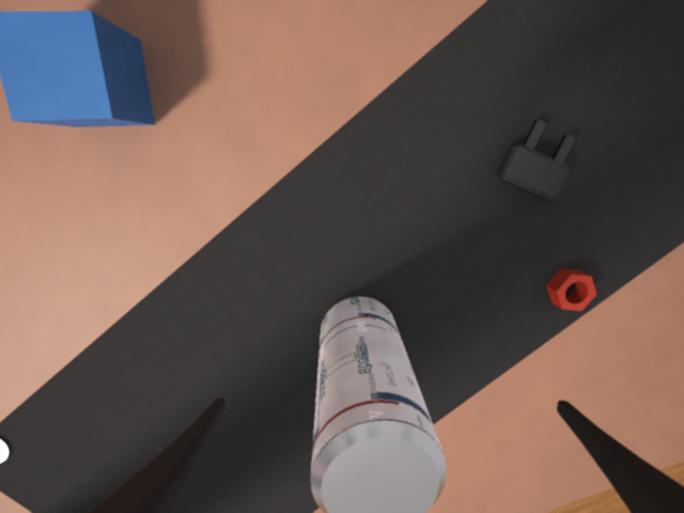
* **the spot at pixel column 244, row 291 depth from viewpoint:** 26.2 centimetres.
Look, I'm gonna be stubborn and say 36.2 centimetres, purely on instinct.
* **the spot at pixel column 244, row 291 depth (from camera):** 26.2 centimetres.
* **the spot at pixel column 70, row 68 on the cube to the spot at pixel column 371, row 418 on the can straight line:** 20.6 centimetres.
